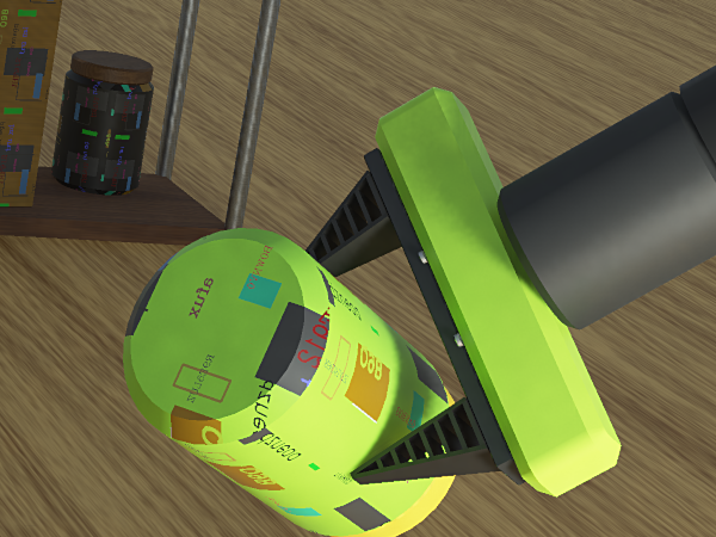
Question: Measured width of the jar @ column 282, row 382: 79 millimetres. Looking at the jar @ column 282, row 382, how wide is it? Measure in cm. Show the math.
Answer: Actual size = 7.9 cm (your figure)
No estimate is needed, so the answer is 7.9 cm.
